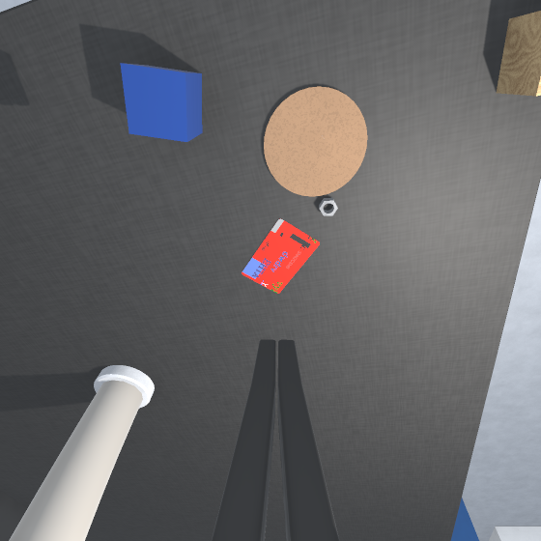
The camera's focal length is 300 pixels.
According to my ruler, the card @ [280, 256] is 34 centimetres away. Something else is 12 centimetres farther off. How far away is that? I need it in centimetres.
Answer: 46
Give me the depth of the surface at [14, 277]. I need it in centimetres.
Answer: 38.2
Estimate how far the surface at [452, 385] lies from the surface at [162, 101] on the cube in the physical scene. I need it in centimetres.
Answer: 51.3
